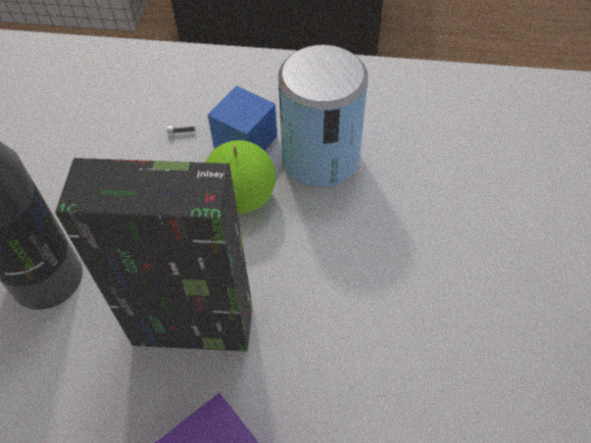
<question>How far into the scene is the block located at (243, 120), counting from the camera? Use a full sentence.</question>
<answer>In camera coordinates, the block located at (243, 120) has a depth of 22.3 in.</answer>
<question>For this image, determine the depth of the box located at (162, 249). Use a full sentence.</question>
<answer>The camera depth at the box located at (162, 249) is 14.5 in.</answer>
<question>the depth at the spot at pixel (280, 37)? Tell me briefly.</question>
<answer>The spot at pixel (280, 37) sits 60 in from the camera.</answer>
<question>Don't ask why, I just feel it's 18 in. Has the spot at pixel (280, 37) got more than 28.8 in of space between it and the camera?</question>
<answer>Yes.</answer>
